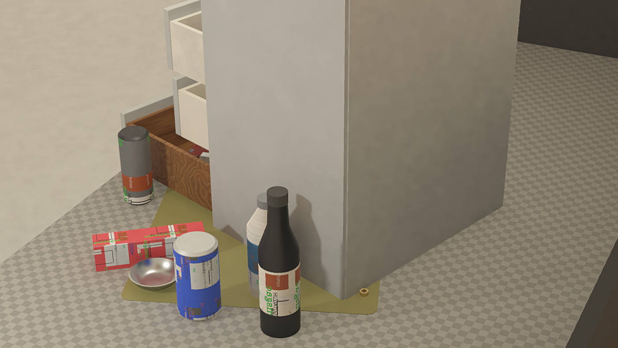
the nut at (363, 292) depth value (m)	1.8
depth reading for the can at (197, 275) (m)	1.7
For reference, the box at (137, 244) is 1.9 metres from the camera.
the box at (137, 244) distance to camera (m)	1.9
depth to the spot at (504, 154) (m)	2
